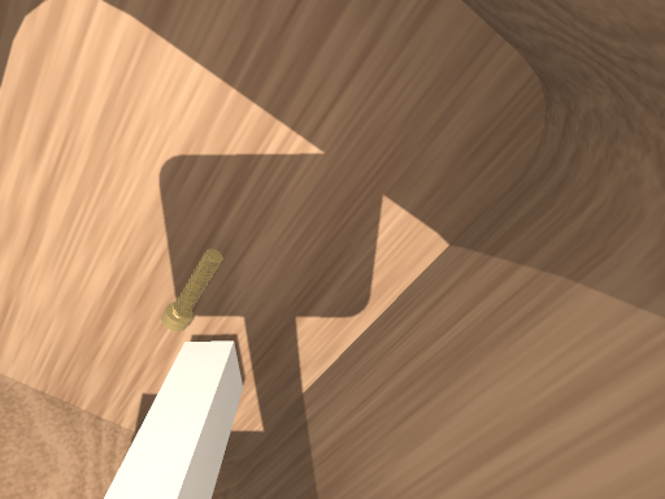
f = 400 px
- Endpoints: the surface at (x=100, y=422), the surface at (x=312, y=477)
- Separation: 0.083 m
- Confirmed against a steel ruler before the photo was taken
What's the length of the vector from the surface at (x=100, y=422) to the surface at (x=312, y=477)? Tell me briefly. From what you told me, 0.083 m.
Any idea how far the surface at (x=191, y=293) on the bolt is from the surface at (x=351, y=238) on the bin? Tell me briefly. I get 0.043 m.
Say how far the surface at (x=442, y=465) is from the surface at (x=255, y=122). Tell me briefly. 0.073 m
